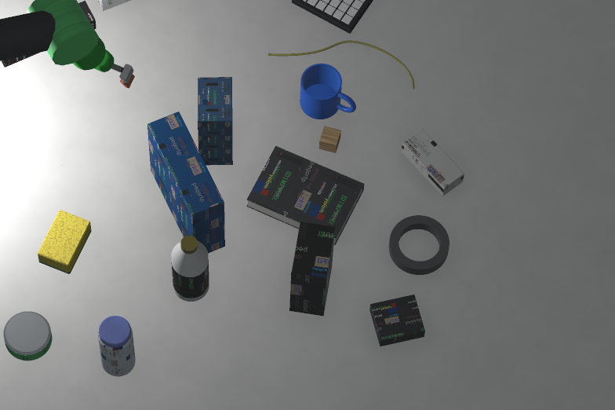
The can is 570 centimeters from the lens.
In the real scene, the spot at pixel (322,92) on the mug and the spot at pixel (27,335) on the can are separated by 95 centimeters, point to point.
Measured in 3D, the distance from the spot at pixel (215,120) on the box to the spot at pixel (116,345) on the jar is 59 centimeters.
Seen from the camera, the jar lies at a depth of 554 centimeters.
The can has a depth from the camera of 570 centimeters.
